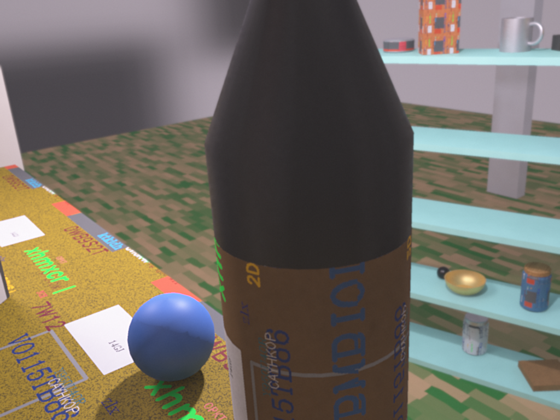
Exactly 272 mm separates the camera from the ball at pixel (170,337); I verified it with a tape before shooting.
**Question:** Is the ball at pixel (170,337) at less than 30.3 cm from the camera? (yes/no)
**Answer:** Yes.

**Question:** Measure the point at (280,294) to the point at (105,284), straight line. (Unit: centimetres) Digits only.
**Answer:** 28.2

